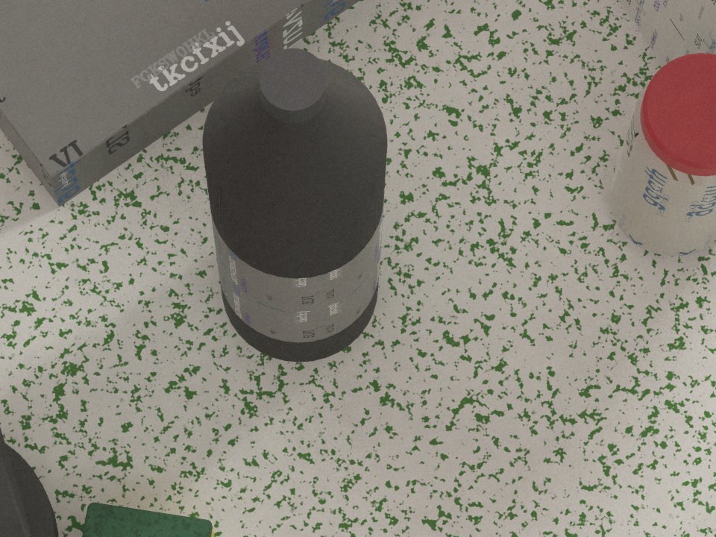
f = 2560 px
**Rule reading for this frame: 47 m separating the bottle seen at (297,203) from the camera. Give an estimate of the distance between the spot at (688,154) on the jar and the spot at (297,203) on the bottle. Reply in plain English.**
9.1 inches

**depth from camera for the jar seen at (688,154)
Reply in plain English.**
That's 51.7 inches.

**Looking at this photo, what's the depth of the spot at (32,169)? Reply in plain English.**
Close to 57.2 inches.

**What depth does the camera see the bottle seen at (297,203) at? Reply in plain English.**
I think there's been a mix-up: it looks like 47 inches, not 47 m.

